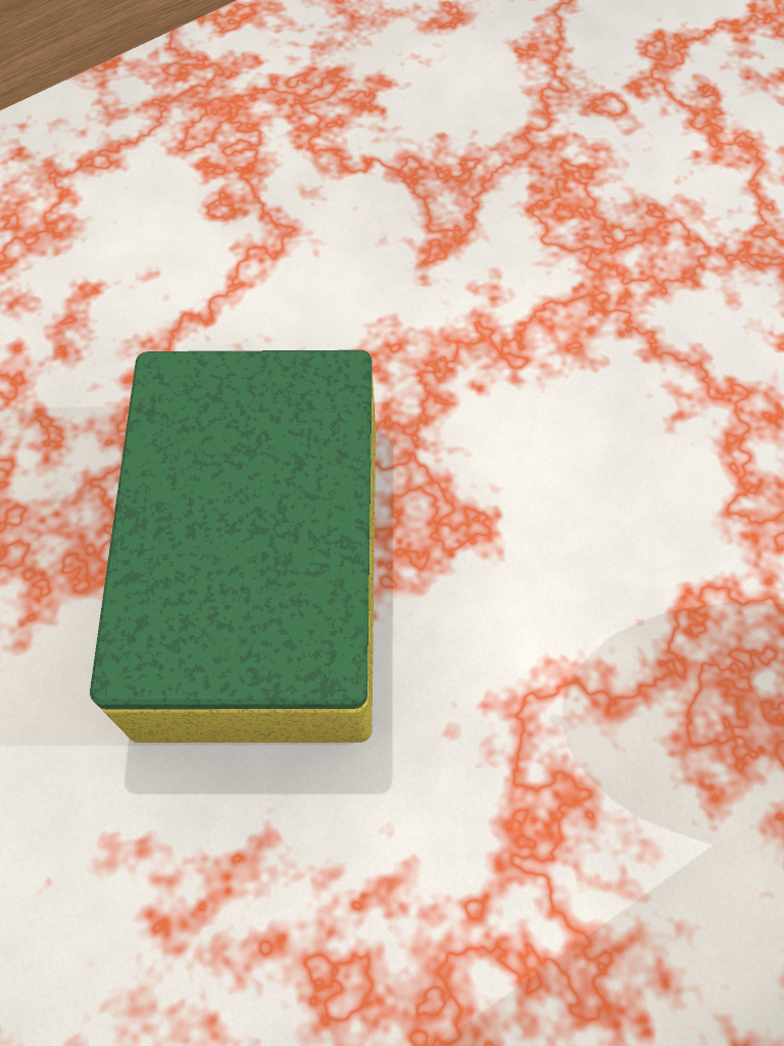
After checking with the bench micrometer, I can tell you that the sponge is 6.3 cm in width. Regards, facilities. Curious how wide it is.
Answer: 6.3 cm
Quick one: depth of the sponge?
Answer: approximately 24.3 cm
